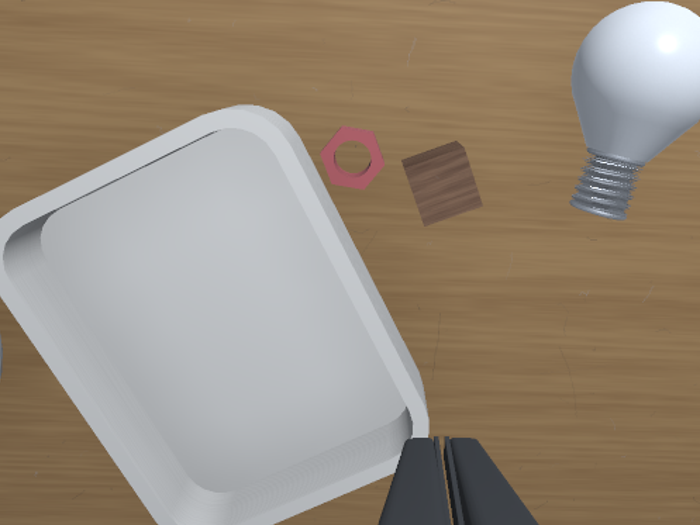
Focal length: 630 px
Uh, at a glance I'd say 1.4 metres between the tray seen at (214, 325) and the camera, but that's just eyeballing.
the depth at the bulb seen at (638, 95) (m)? approx. 0.23 metres
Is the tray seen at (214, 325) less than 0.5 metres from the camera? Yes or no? yes
